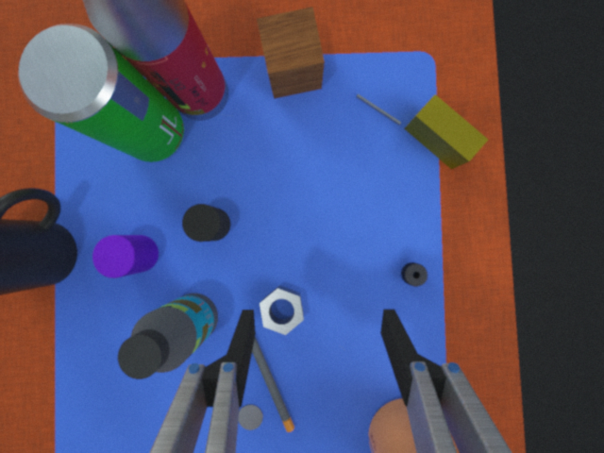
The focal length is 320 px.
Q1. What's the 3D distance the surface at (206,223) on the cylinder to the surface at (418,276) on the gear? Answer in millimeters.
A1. 208 mm

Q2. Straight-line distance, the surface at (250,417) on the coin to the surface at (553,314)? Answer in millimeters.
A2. 1350 mm

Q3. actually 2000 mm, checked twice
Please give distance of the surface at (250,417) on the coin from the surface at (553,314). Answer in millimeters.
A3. 2000 mm

